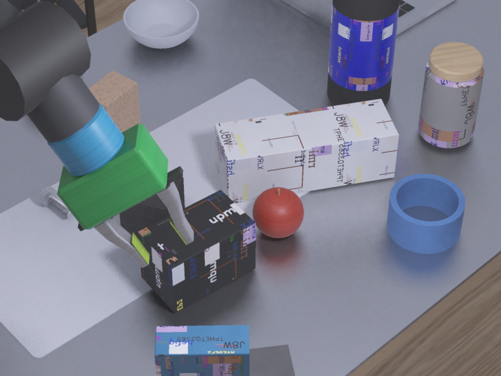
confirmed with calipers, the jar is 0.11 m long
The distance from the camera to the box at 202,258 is 1.11 m.
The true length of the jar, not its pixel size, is 0.11 m.
